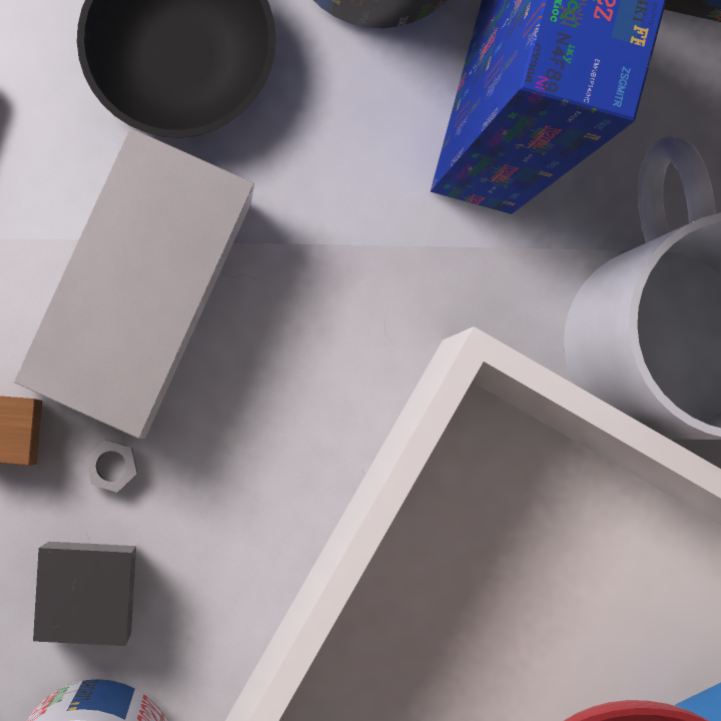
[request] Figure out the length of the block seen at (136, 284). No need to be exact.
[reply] I'd say 11 cm.
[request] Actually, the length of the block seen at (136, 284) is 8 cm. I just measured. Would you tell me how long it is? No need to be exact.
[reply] It's 8 cm long.
